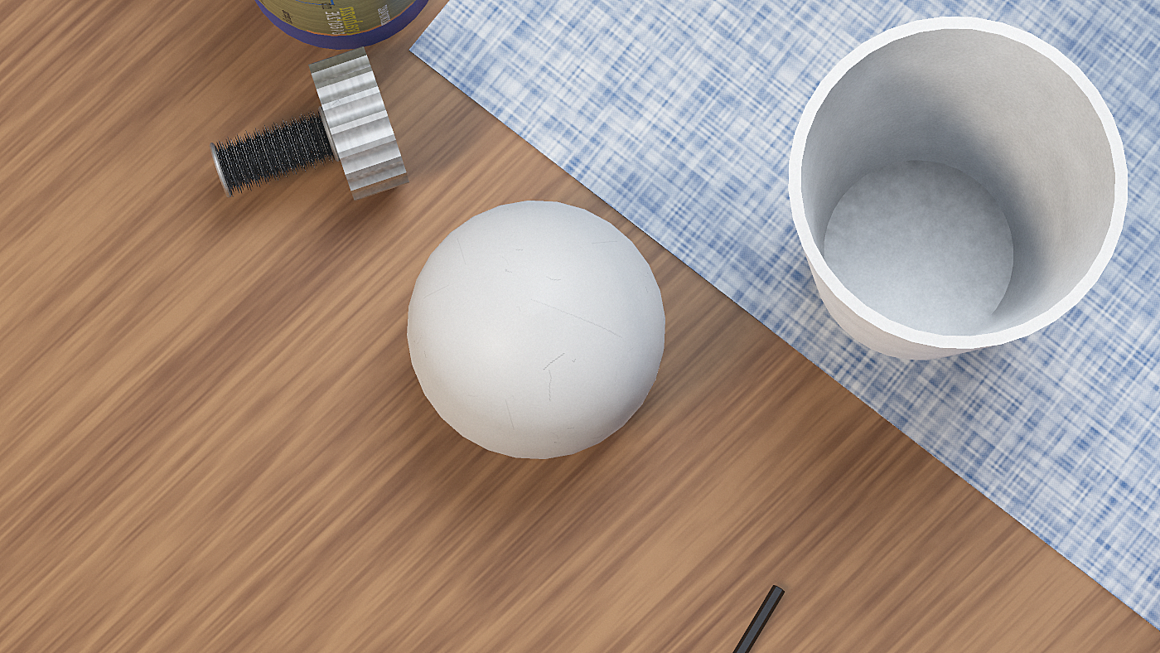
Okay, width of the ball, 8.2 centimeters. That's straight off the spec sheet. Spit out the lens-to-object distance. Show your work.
True size = 8.2 cm (from the question)
Edges: (408, 323), (664, 335)
Apparent size = √((664 - 408)² + (335 - 323)²) = 256 px
Focal length ≈ 3170 px
Distance = focal length × true size / apparent size = 3170 × 8.2 / 256 = 101.5 cm
